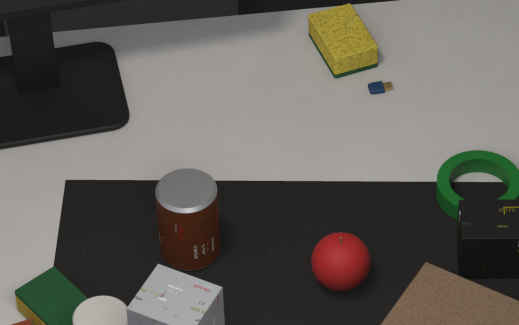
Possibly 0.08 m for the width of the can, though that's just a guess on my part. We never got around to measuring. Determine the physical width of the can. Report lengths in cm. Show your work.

Distance from the camera ≈ 239.6 cm
Opposite edges: (157, 221), (218, 217)
Size in the image = √((218 - 157)² + (221 - 217)²) = 61 px
Focal length ≈ 2000 px
True size = distance from the camera · size in the image / focal length = 239.6 · 61 / 2000 = 7.3 cm
